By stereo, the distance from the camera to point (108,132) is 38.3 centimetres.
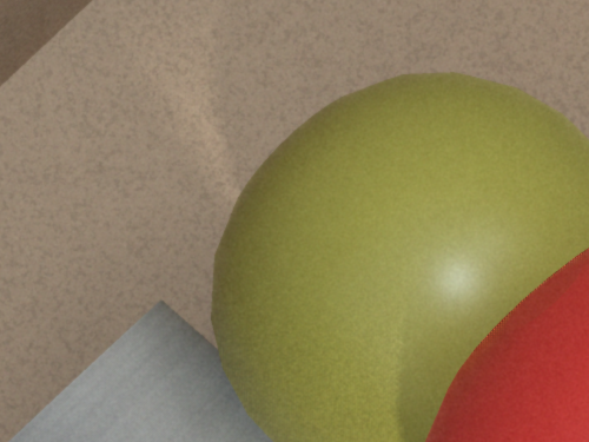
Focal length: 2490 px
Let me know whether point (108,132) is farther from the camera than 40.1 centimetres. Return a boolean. false
